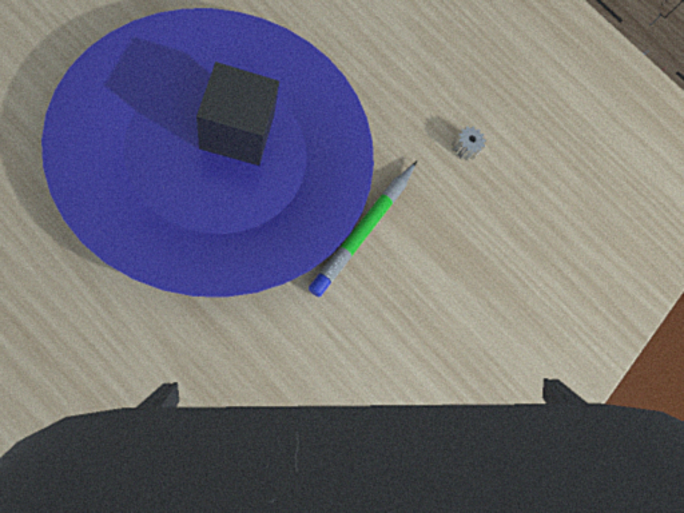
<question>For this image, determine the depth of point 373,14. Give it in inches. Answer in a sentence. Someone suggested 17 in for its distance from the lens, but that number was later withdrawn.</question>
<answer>Seen from the camera, point 373,14 lies at a depth of 17.6 in.</answer>
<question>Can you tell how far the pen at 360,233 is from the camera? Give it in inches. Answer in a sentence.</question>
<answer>The pen at 360,233 has a depth from the camera of 14.7 in.</answer>
